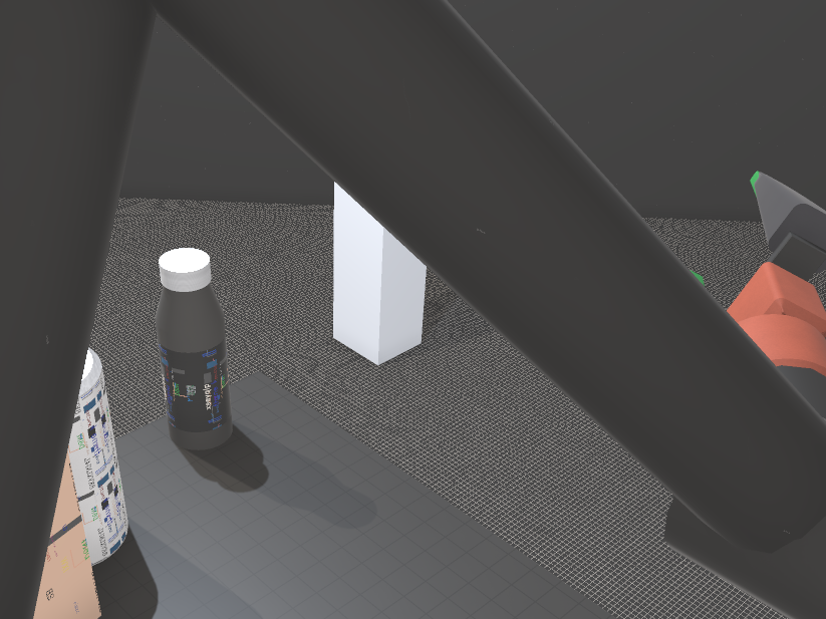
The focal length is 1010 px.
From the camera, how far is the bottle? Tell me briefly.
It's about 0.618 metres away.
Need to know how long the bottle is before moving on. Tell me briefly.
I'd say 0.133 metres.
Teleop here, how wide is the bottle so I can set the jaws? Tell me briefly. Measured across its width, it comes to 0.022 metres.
0.022 metres wide.
